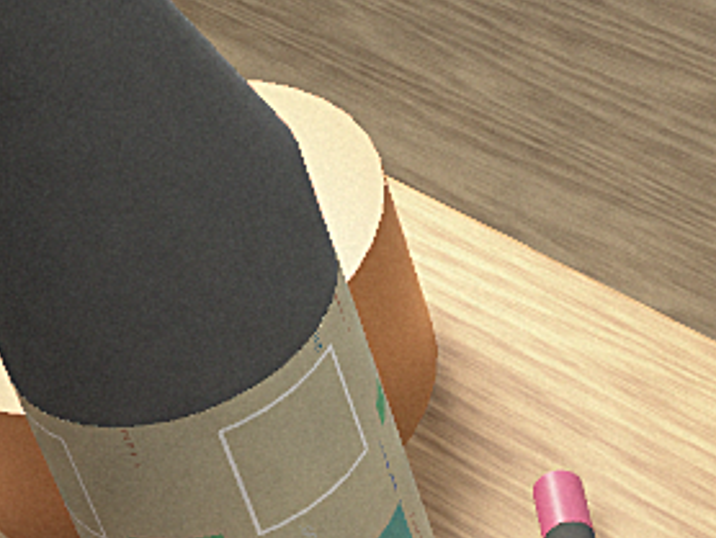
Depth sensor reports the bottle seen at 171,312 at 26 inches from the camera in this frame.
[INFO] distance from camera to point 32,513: 34.5 inches.
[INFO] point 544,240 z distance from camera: 104.5 inches.
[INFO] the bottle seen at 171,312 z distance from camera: 26 inches.
